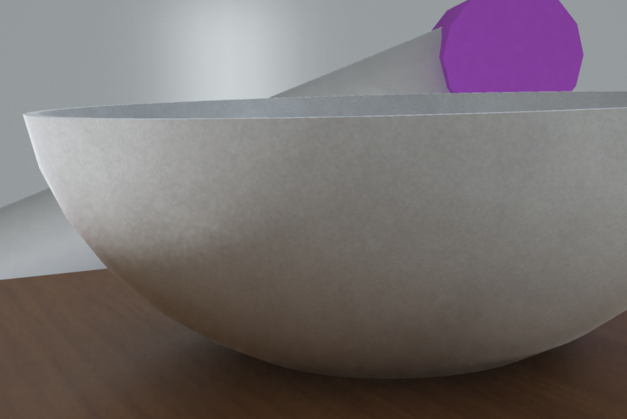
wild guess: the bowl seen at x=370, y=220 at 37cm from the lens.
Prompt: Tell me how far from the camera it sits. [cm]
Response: 18

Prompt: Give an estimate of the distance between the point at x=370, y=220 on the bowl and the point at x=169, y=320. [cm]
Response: 13

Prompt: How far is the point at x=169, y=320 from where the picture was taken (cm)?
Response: 29

